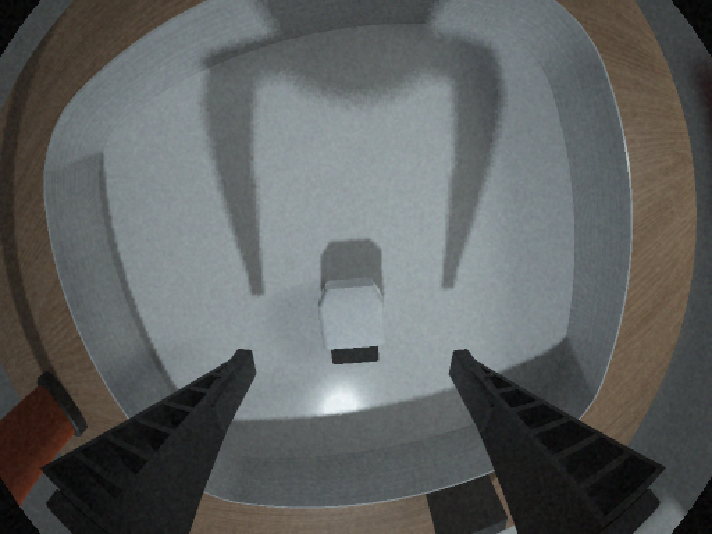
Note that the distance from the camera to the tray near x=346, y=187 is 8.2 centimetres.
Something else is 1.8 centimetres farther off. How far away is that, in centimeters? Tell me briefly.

That comes to 10 centimetres.

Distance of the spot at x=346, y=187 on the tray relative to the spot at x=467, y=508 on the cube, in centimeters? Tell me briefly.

It comes to 20.9 centimetres.

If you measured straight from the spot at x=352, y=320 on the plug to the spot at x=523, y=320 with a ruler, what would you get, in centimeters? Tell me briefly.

8 centimetres

